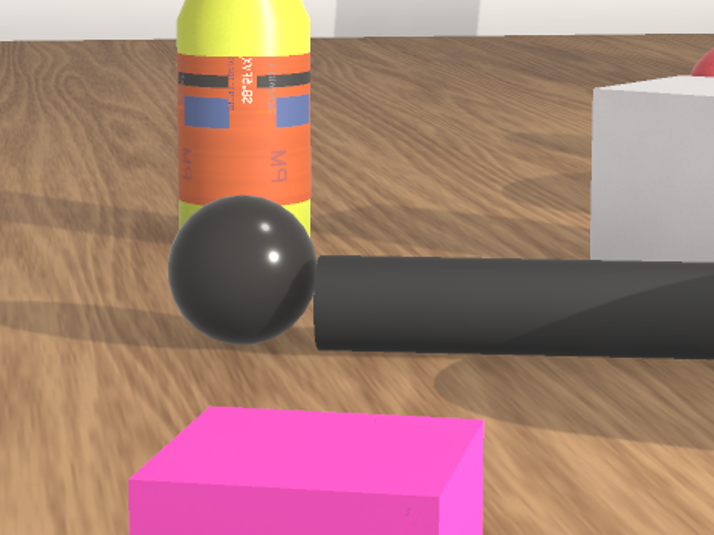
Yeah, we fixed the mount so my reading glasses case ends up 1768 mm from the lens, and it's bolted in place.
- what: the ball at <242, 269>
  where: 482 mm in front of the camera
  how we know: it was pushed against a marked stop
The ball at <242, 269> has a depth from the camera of 482 mm.
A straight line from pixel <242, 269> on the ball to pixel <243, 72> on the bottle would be 146 mm long.
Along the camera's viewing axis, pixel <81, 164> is 819 mm out.
